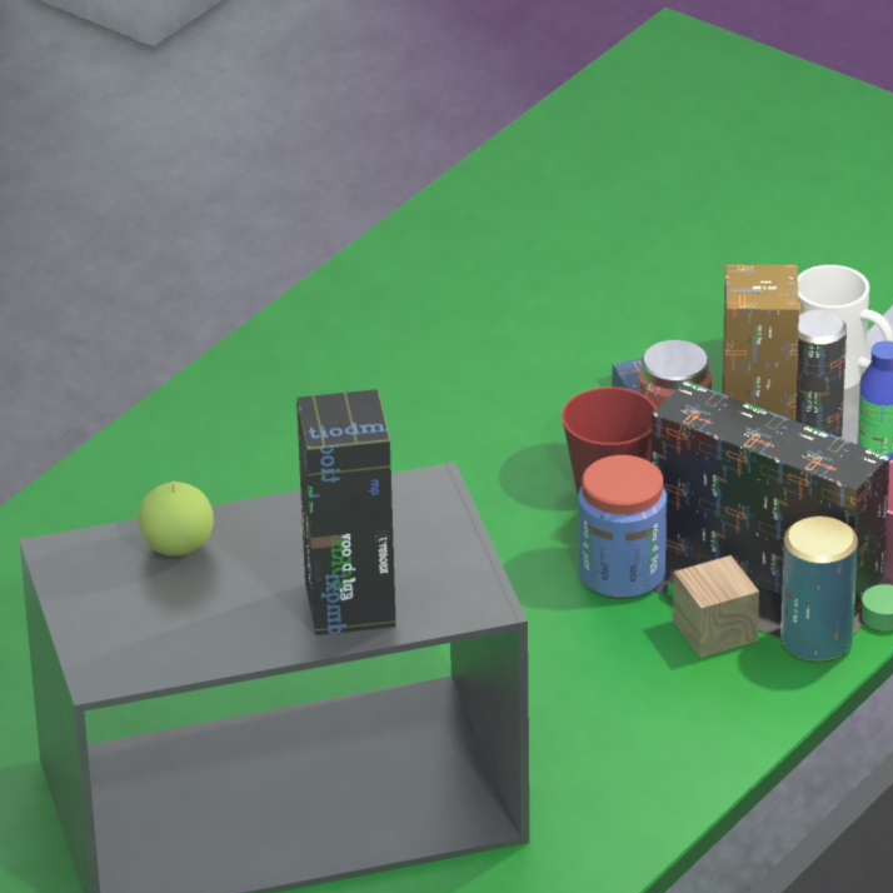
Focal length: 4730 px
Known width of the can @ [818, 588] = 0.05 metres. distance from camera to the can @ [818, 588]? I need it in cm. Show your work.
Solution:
Real span = 5.0 cm (as stated)
Edges: (783, 587), (854, 590)
Apparent span = √((854 - 783)² + (590 - 587)²) = 71 px
Distance = focal length × real span / apparent span = 4730 × 5.0 / 71 = 333.1 cm
